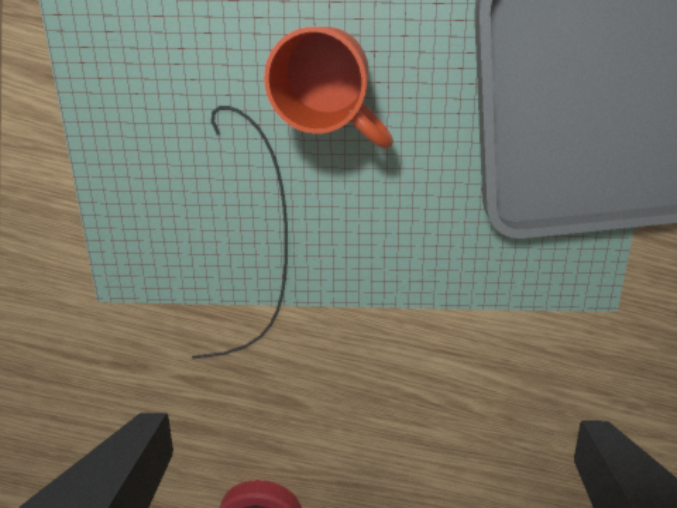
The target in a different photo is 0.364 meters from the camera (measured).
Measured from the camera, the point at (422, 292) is 0.503 meters away.
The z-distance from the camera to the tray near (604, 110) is 0.429 meters.
